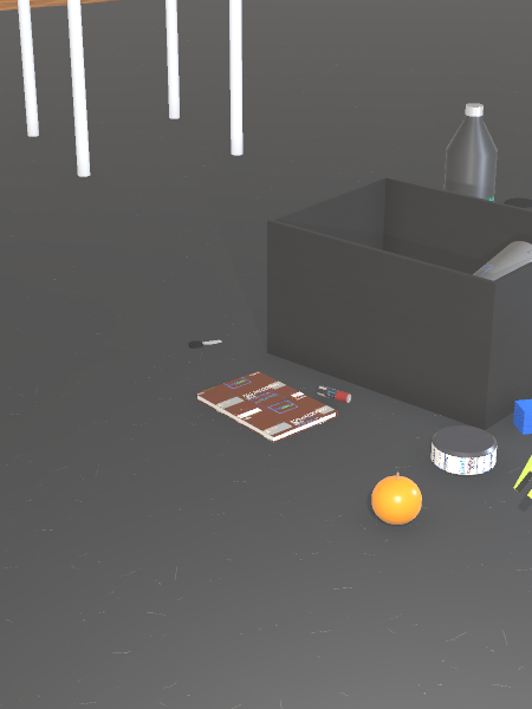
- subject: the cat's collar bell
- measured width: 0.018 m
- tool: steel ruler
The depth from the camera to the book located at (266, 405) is 1.9 m.
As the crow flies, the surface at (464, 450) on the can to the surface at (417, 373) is 0.2 m.
